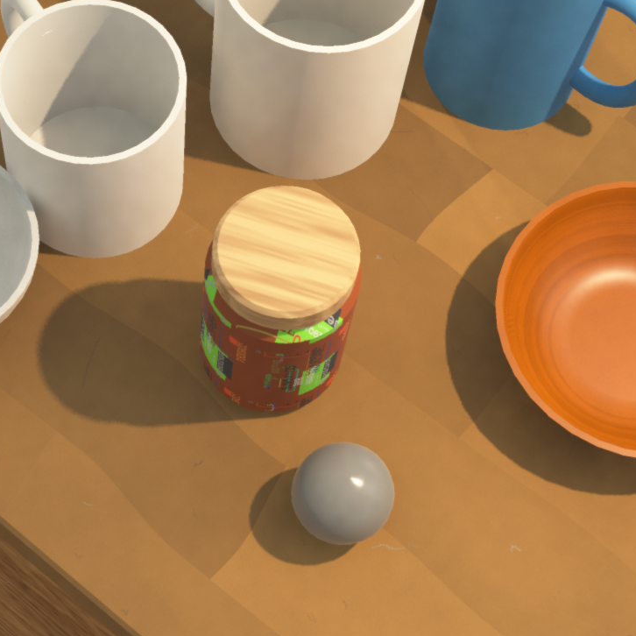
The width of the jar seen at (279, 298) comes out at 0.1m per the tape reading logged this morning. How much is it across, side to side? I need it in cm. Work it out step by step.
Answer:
Real size = 10.0 cm (your figure)
So the width is 10.0 cm.
